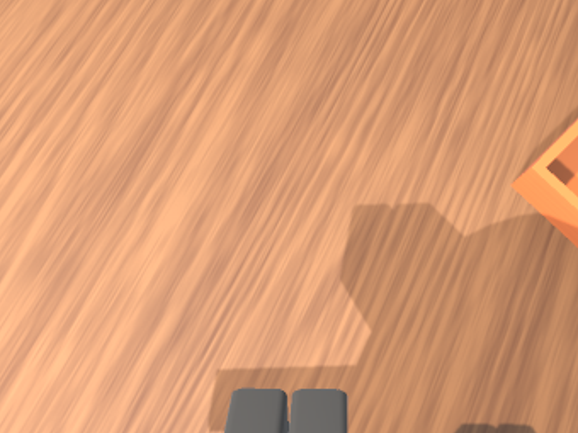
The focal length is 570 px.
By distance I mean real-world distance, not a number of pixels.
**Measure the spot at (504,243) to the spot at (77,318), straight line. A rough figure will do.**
approximately 7in

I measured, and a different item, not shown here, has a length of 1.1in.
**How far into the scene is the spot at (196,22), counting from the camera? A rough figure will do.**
approximately 10in

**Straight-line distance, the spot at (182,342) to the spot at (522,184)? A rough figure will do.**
approximately 6in

